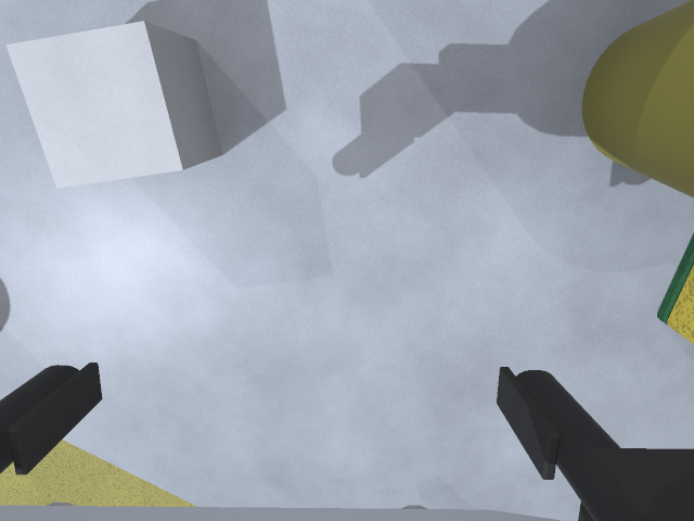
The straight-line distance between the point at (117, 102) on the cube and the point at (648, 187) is 7.5 in.
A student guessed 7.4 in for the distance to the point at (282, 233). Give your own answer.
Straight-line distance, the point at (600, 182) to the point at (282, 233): 5 in.
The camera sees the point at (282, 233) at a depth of 7.3 in.
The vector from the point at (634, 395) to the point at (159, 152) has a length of 8.7 in.
